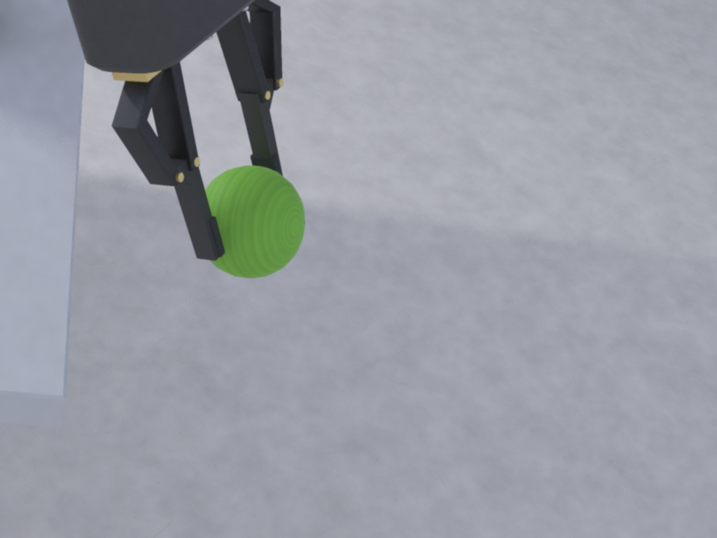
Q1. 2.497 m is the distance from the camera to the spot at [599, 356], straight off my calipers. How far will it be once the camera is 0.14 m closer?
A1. 2.357 m.

